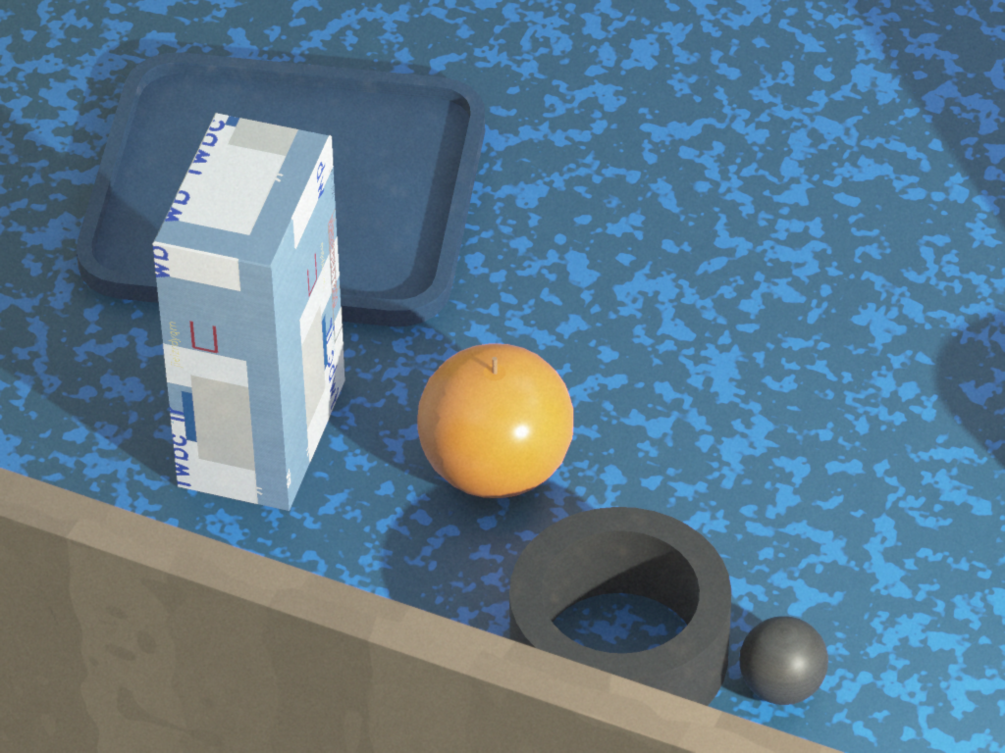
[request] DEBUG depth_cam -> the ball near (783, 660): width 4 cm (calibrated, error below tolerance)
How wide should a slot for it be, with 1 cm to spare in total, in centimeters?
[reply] 5 cm
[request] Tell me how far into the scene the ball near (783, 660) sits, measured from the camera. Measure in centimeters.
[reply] 187 cm
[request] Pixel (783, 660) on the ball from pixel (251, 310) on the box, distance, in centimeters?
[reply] 29 cm
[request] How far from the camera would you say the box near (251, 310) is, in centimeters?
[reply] 188 cm
